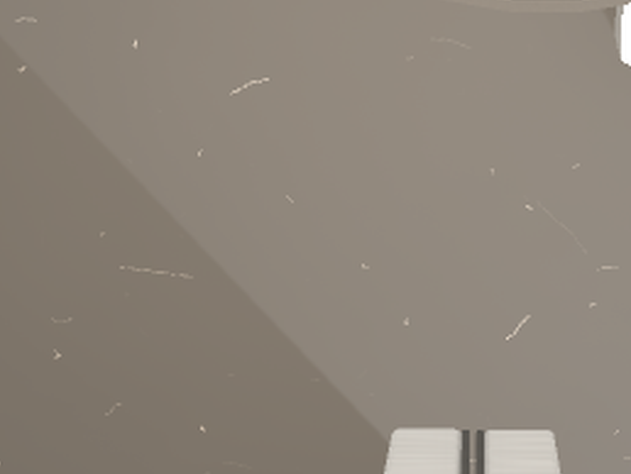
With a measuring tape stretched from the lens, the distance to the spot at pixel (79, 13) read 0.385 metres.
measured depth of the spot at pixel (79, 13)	0.385 metres.
